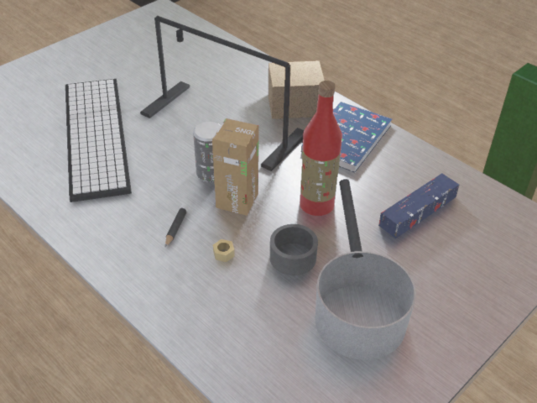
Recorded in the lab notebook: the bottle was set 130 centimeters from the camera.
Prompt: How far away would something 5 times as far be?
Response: Going by the figure you gave, it's 650 centimeters.

